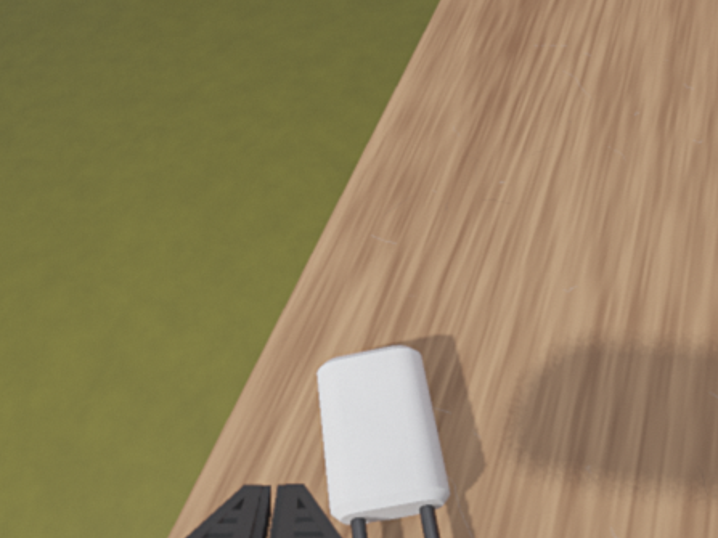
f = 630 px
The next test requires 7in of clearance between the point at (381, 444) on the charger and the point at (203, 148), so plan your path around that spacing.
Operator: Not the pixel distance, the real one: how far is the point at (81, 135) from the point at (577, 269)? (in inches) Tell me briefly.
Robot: Somewhere around 62in.
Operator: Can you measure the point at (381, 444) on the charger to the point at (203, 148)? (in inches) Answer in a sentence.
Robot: It comes to 53.5in.
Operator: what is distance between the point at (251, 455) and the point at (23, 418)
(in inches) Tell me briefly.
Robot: Just about 43.1in.
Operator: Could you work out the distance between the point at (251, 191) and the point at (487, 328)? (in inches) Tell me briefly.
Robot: About 46.2in, straight-line.
